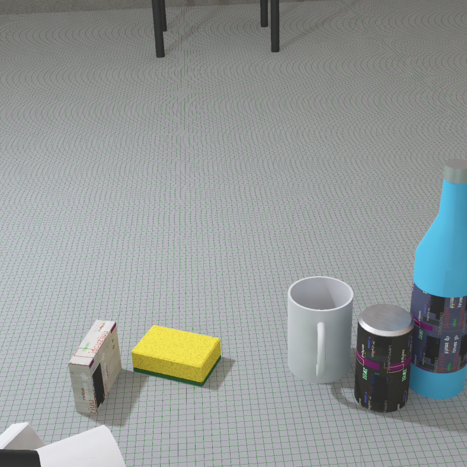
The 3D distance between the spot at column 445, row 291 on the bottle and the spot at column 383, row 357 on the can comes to 0.105m.
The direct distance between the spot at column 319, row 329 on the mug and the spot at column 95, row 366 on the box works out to 0.278m.
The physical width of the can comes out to 0.063m.
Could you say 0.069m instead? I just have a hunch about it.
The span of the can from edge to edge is 0.063m.
